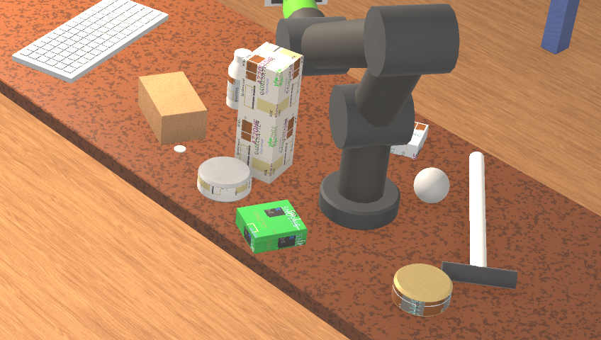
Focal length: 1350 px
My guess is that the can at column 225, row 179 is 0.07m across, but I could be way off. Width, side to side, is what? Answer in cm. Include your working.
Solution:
Distance ≈ 210.3 cm
Endpoints: (198, 179), (251, 179)
Apparent size = 251 - 198 = 53 px
Physical size = distance × apparent size / focal length = 210.3 × 53 / 1350 = 8.3 cm
